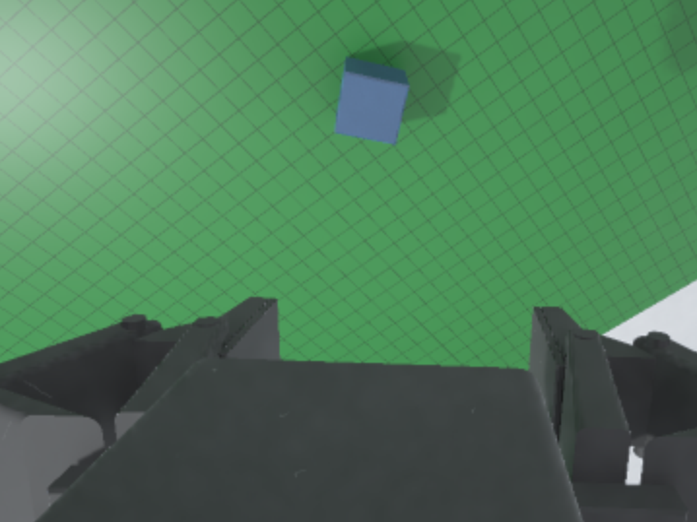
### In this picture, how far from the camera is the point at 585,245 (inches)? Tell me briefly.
Relative to the camera, the point at 585,245 sits at a depth of 11.9in.

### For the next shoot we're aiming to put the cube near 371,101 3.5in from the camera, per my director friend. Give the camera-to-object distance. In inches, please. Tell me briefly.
Measured from the camera, the cube near 371,101 is 9.1in away.

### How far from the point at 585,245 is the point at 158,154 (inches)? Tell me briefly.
Between the point at 158,154 and the point at 585,245, the distance is 9.3in.

